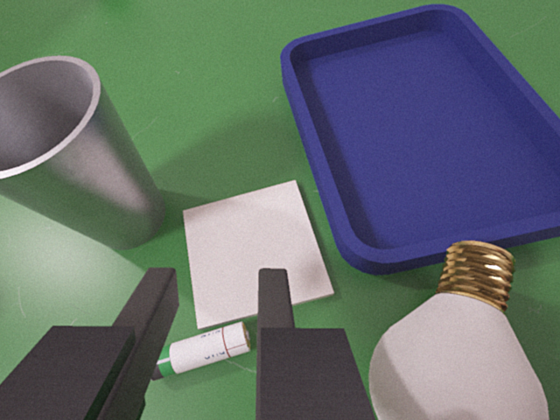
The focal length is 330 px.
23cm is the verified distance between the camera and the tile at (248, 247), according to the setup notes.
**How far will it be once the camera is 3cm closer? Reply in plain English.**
That would be 20cm.

